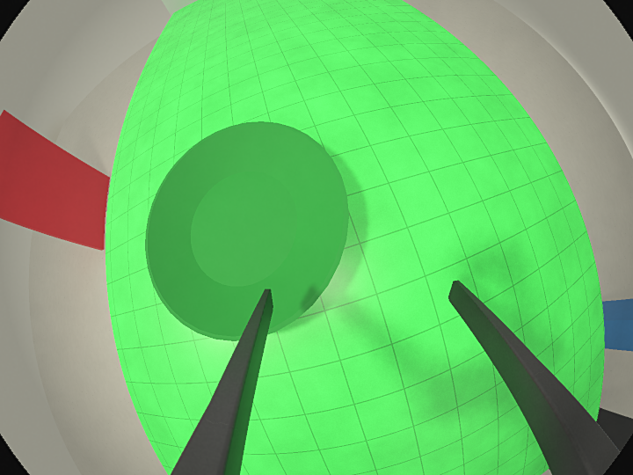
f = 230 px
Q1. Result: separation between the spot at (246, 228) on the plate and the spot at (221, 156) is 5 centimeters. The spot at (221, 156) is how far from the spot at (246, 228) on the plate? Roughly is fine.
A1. 5 centimeters.

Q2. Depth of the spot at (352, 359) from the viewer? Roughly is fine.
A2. 10 centimeters.

